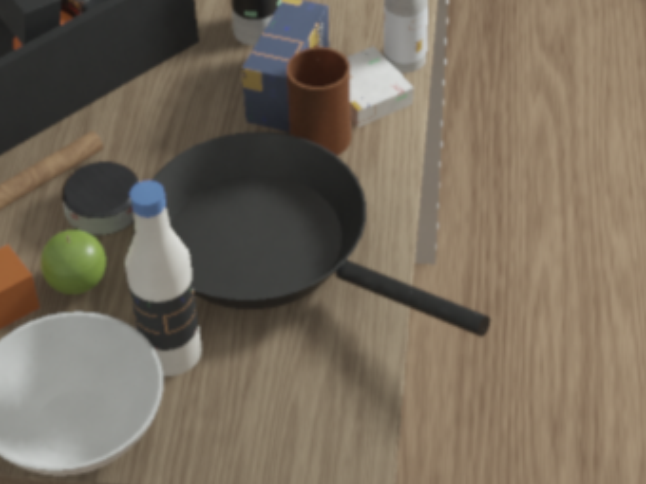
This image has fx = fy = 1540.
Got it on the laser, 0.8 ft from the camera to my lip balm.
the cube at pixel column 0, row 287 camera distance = 5 ft
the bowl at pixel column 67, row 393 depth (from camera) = 4.9 ft
